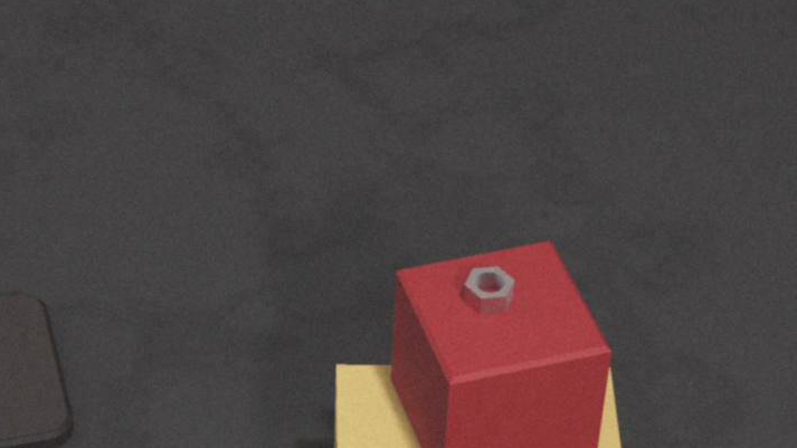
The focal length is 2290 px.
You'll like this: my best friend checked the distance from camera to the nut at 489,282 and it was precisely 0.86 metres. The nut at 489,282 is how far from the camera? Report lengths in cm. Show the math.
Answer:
Depth = 86.0 cm (given)
So the depth is 86.0 cm.
